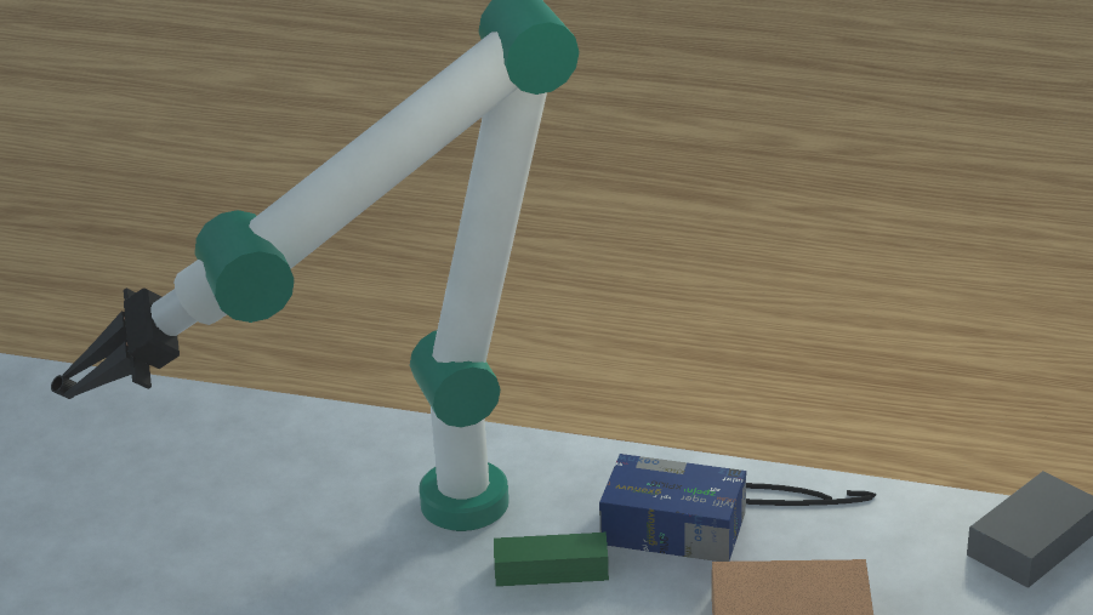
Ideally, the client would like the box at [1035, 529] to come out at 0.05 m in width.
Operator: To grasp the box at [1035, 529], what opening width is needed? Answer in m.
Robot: 0.1 m
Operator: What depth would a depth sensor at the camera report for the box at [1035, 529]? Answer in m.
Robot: 2.54 m
